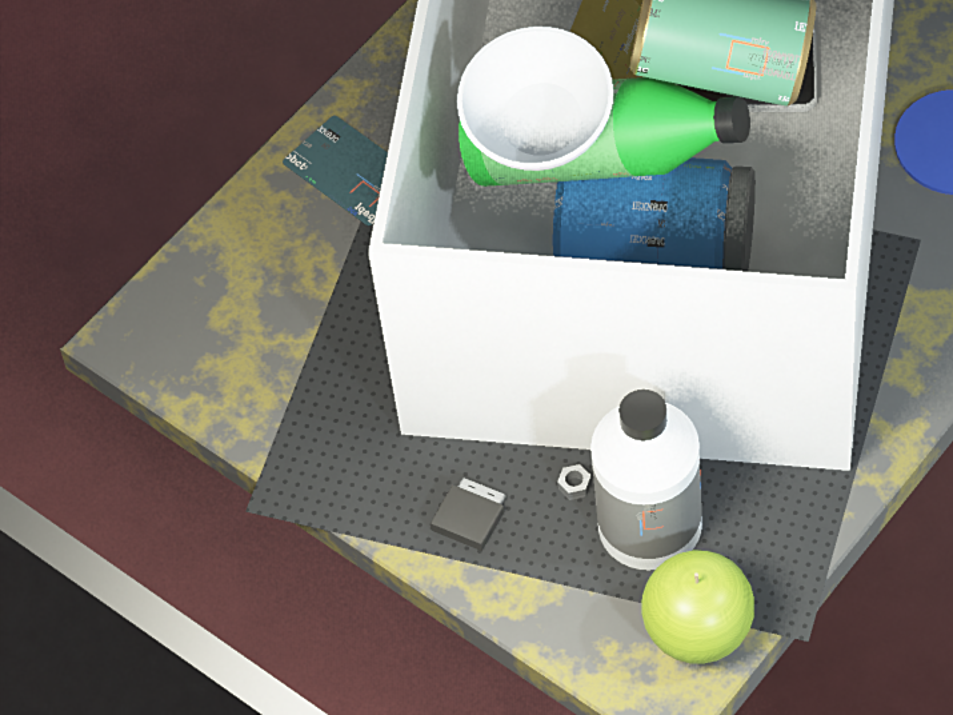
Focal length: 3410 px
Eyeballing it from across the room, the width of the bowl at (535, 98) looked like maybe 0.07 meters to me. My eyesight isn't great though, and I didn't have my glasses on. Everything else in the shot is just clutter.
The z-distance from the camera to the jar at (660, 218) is 2.28 meters.
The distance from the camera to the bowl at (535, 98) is 2.23 meters.
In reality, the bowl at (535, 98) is 0.1 meters wide.
